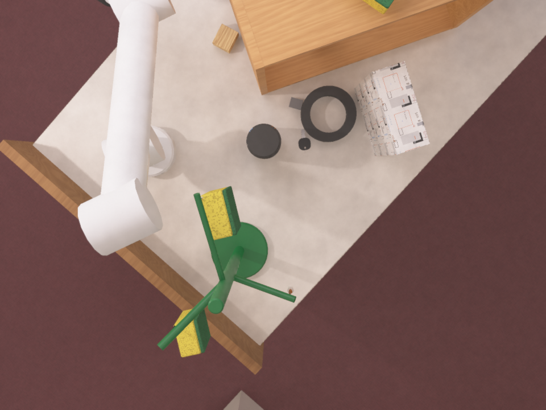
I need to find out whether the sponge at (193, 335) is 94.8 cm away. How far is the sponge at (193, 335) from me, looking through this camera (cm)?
93.8

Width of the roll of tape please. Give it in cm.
11.2

